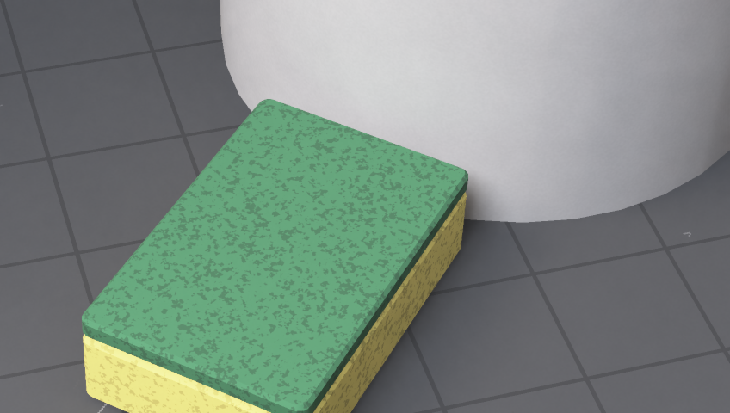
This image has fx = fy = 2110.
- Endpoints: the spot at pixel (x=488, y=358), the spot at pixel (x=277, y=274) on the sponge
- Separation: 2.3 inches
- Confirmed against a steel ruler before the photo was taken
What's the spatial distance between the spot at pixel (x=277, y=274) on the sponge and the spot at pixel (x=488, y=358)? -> The answer is 2.3 inches.
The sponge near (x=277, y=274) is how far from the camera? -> Depth: 19.3 inches.
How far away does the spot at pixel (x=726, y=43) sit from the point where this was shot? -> The camera is 20.8 inches from the spot at pixel (x=726, y=43).
